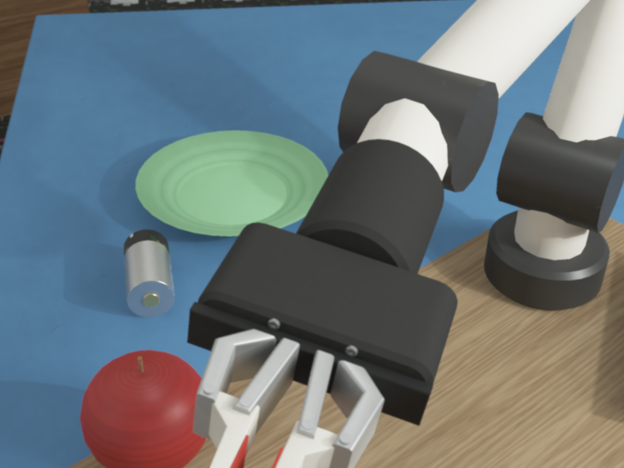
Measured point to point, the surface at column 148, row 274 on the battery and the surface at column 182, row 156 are 188 millimetres apart.
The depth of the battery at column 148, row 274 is 639 millimetres.
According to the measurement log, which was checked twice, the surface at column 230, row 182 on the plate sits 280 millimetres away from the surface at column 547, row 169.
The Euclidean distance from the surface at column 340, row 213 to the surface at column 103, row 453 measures 198 millimetres.
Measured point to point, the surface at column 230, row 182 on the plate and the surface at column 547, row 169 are 280 millimetres apart.
